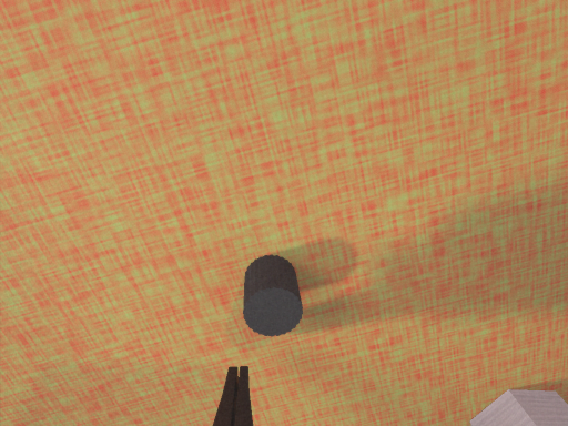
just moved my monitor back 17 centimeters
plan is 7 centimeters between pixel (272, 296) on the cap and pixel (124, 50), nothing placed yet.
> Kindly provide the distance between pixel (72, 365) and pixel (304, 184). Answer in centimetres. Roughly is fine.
11 centimeters
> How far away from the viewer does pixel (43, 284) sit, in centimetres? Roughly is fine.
12 centimeters
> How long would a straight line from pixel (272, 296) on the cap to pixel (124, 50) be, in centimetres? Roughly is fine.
8 centimeters
